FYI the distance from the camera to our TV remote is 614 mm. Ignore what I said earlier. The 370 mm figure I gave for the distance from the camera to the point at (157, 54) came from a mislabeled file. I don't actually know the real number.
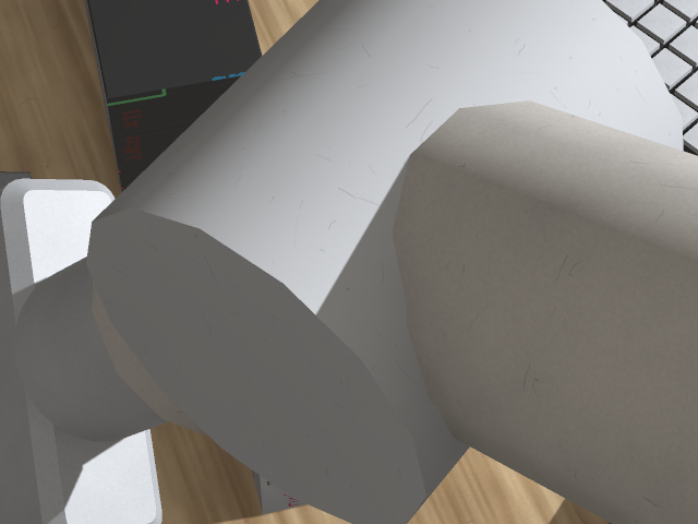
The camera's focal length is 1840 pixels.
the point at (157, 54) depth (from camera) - 735 mm
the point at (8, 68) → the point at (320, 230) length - 547 mm
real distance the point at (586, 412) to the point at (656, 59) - 552 mm
